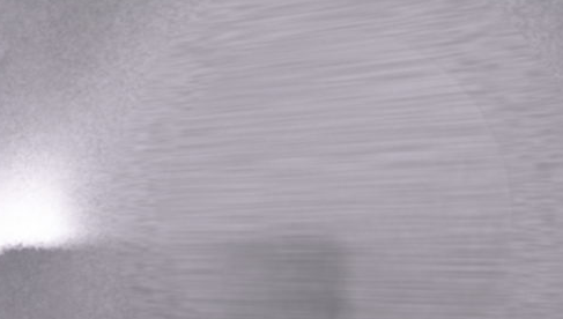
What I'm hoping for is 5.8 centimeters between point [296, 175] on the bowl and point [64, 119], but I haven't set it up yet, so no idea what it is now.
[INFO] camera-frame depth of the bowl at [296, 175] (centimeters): 13.1
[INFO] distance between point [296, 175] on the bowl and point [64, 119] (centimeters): 5.2
